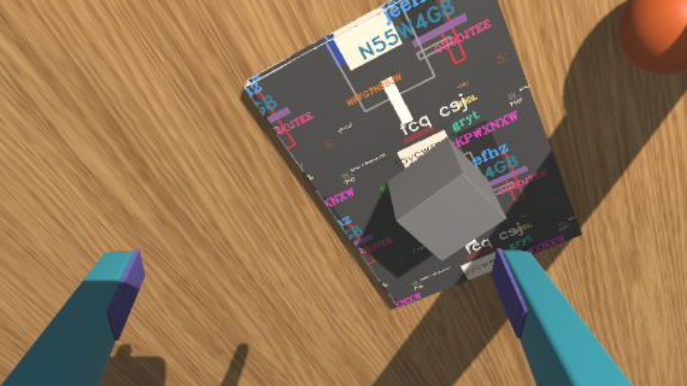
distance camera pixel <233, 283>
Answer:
Pixel <233, 283> has a depth from the camera of 348 millimeters.
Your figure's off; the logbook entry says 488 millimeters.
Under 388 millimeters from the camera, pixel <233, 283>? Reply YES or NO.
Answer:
NO
